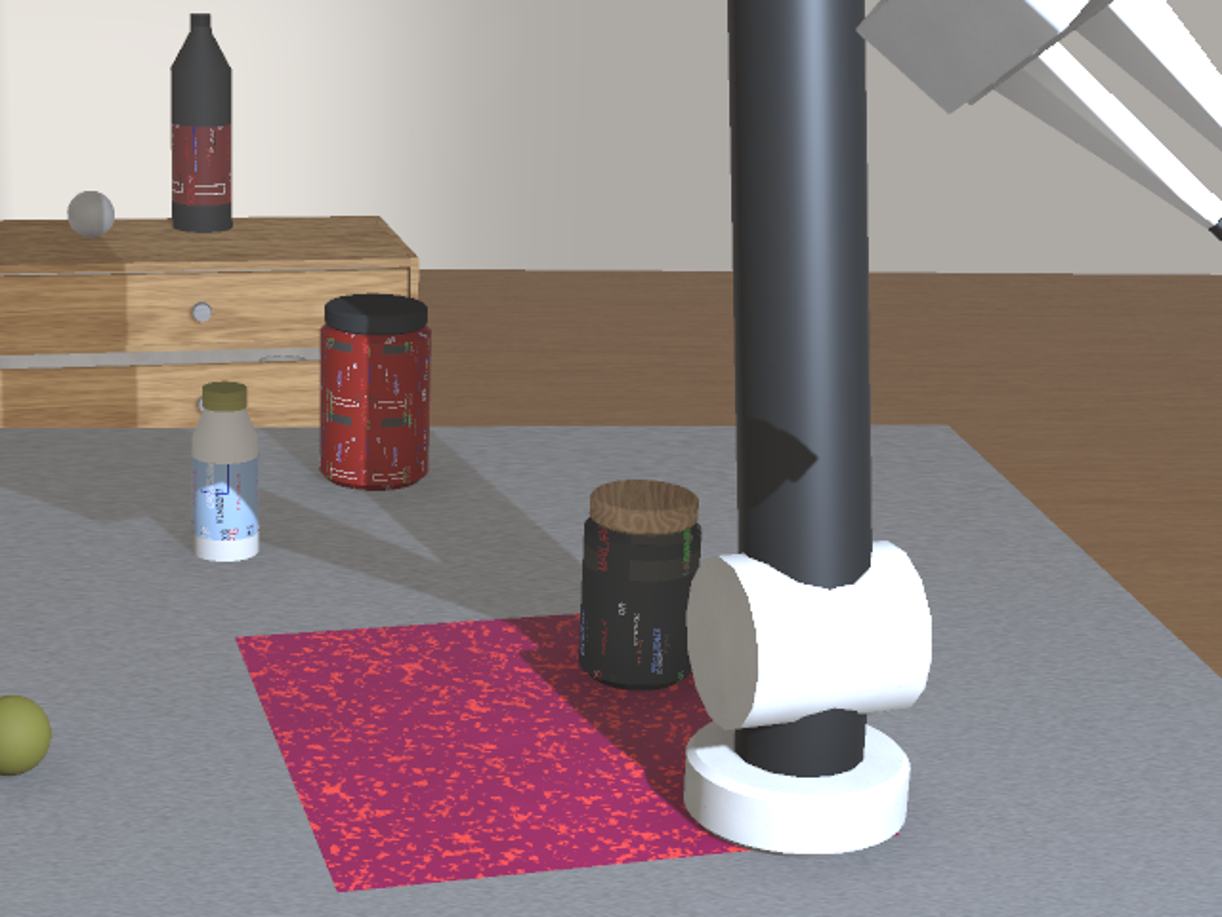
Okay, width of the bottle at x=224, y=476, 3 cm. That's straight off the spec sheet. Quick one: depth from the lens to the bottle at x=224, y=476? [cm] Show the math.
Physical span: about 3.0 cm (from the question)
Edge pixels: (191, 471), (256, 471)
Apparent span = 256 - 191 = 65 px
Focal length: about 2270 px
Depth = focal length * physical span / apparent span = 2270 * 3.0 / 65 = 104.8 cm
